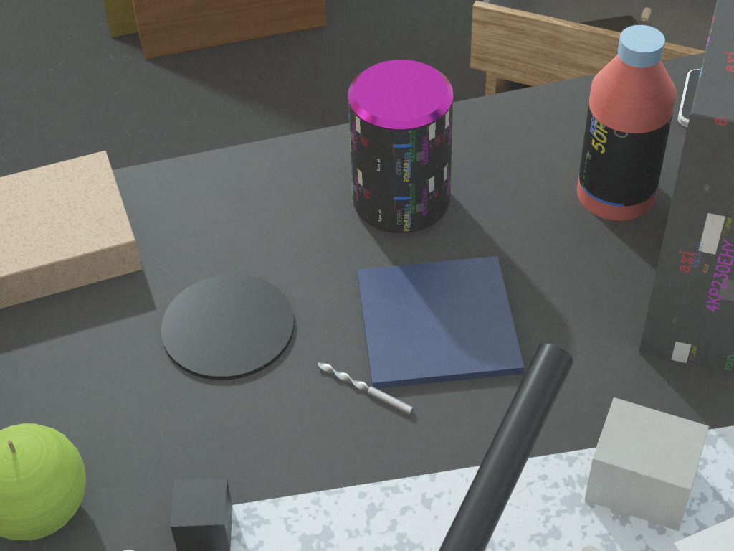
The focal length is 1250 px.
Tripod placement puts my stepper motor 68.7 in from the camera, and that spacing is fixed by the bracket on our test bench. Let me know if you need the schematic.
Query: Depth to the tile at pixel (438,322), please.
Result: Approximately 34 in.
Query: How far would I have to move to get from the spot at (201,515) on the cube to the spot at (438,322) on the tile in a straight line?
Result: approx 8.8 in
